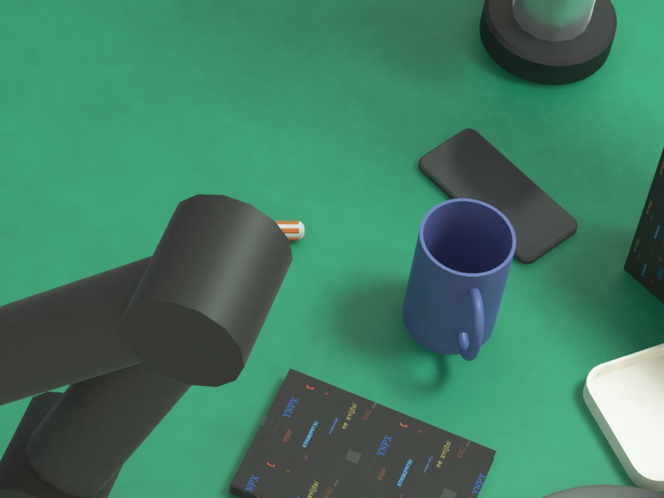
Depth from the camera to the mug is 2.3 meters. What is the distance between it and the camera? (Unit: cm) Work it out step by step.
Depth = 230.0 cm (your figure)
No estimate is needed, so the answer is 230.0 cm.
